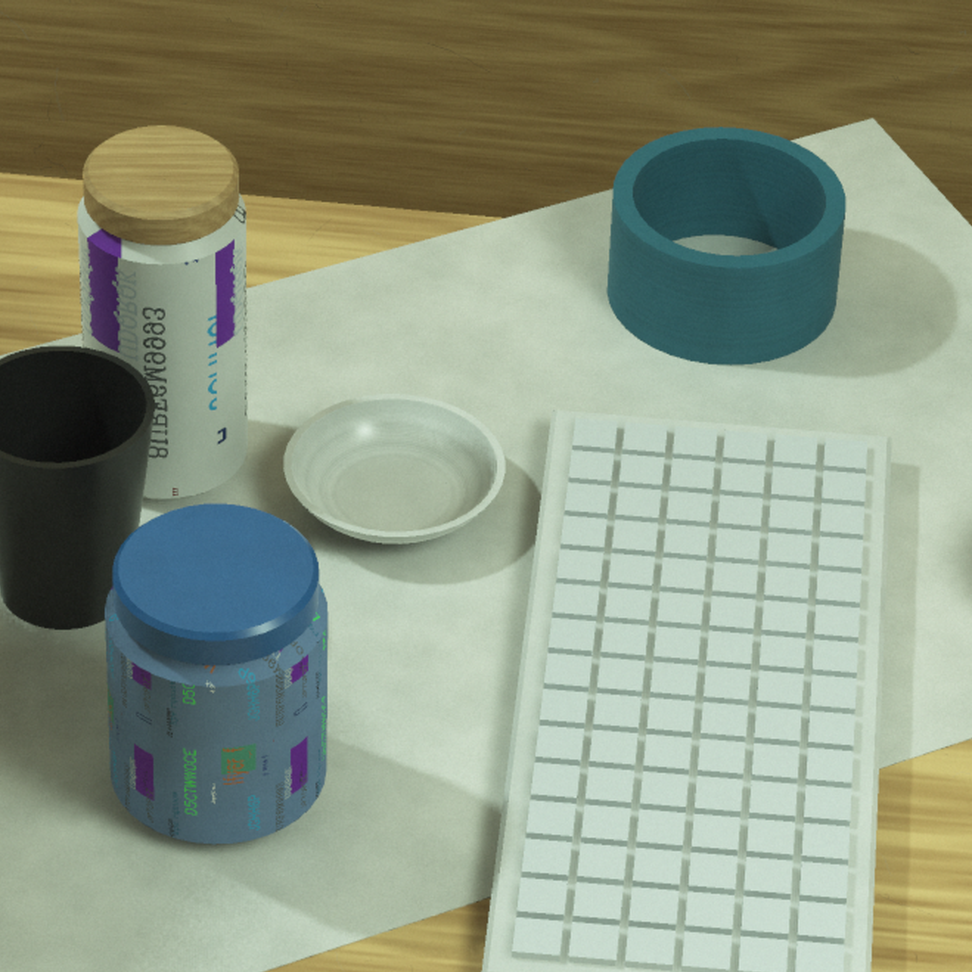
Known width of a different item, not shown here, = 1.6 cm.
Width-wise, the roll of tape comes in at 9 cm.
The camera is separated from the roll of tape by 180 cm.
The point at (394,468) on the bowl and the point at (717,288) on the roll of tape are 15 cm apart.
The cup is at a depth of 163 cm.
